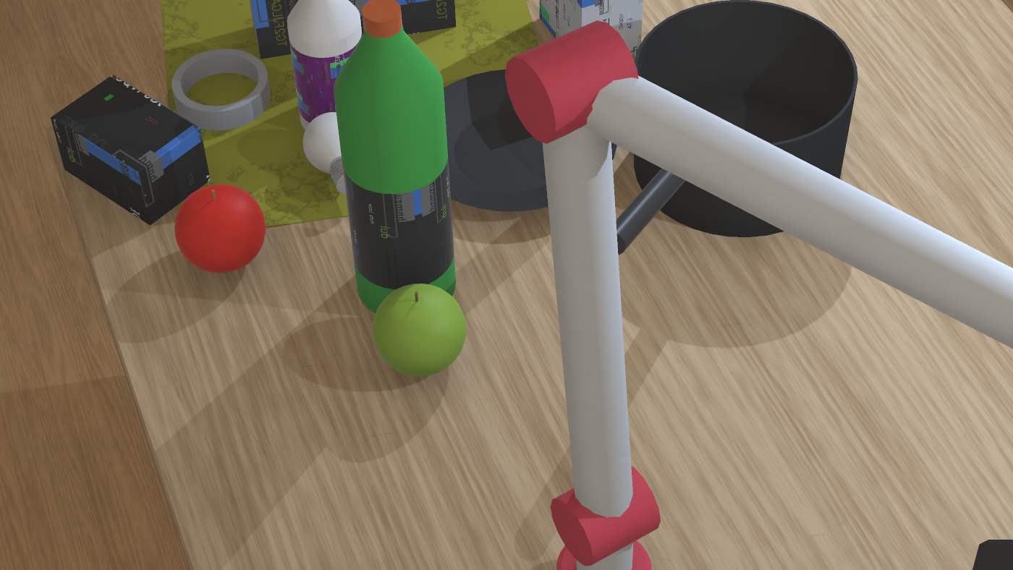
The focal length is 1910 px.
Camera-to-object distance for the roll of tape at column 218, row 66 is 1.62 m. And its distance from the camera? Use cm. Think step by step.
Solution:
Depth ≈ 162.0 cm (as stated)
Answer: 162.0 cm
